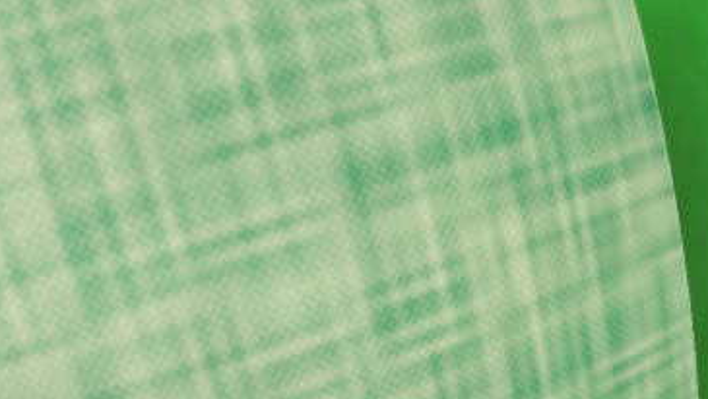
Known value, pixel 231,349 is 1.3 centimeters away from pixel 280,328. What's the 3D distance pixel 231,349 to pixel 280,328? 1.3 centimeters.
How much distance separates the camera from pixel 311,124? 19.3 centimeters.
